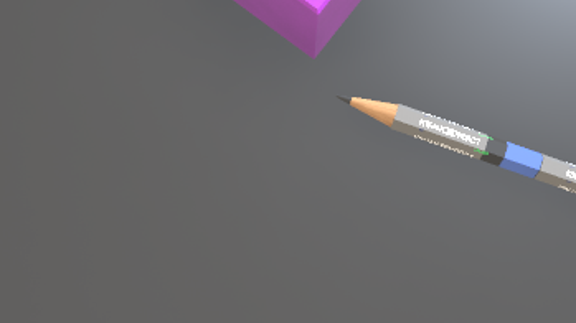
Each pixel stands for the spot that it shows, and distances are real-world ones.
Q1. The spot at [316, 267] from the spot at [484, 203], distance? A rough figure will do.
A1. 7 cm

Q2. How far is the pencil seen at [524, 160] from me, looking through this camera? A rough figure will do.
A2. 23 cm

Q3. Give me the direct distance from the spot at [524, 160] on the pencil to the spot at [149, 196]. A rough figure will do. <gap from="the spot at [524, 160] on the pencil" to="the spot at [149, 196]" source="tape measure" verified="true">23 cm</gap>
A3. 23 cm

